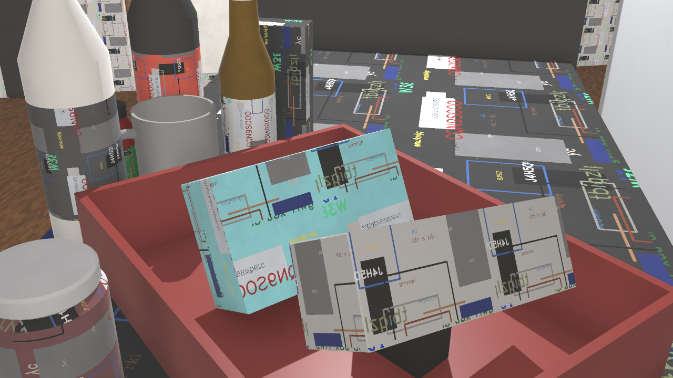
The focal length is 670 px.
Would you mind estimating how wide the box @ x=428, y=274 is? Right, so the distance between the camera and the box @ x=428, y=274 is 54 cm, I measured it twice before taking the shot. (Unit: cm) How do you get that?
Distance from the camera ≈ 54.0 cm (as stated)
Edges: (423, 219), (443, 328)
Apparent span = sqrt((443 - 423)^2 + (328 - 219)^2) = 111 px
Actual span = distance from the camera * apparent span / focal length = 54.0 * 111 / 670 = 8.9 cm
